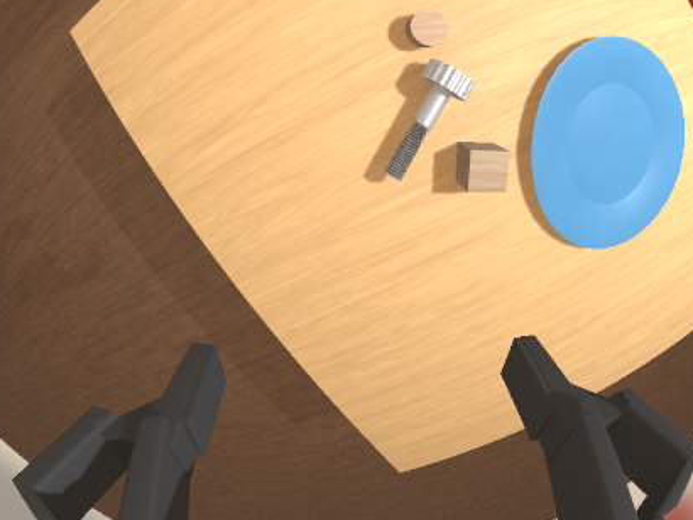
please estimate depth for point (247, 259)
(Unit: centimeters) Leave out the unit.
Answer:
41.4
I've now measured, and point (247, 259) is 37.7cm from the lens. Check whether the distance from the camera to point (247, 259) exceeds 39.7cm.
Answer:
no
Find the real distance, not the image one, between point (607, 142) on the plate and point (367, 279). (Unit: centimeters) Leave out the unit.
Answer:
31.4
